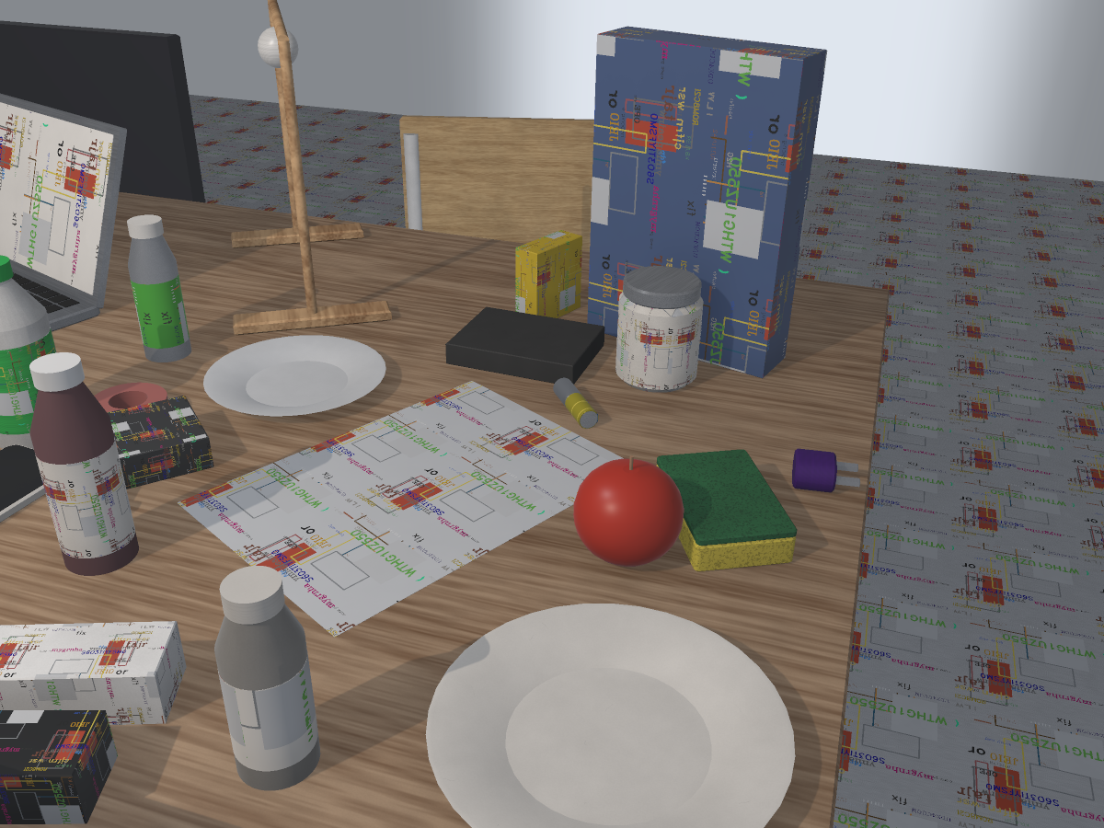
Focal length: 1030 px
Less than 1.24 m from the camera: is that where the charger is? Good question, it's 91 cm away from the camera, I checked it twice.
yes
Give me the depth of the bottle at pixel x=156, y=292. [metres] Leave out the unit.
1.092
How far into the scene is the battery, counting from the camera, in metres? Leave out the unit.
1.024
